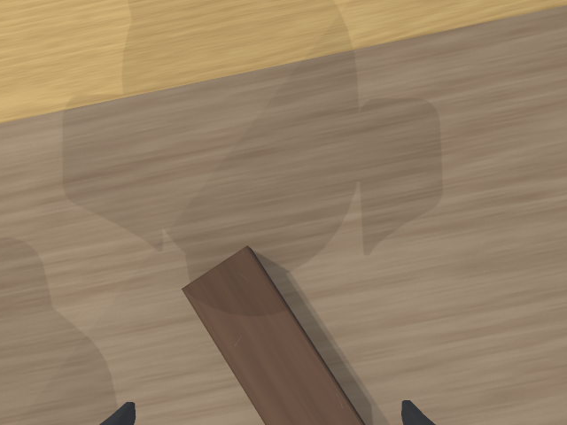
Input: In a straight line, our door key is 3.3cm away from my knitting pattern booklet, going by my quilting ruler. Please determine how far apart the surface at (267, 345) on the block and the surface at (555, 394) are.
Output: approximately 12cm
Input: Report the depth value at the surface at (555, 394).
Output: approximately 23.1cm
